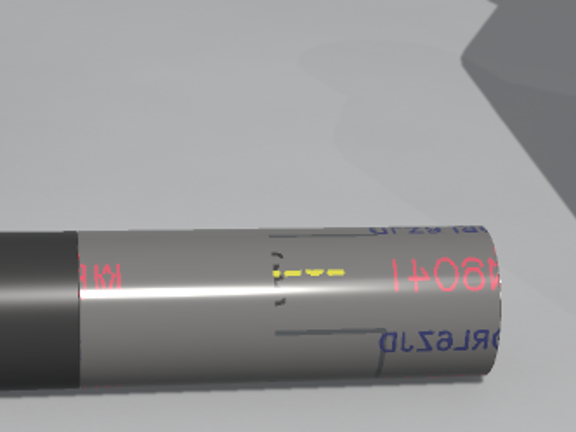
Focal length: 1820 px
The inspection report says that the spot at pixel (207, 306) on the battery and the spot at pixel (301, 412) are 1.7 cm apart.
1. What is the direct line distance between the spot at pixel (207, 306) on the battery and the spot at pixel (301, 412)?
1.7 cm
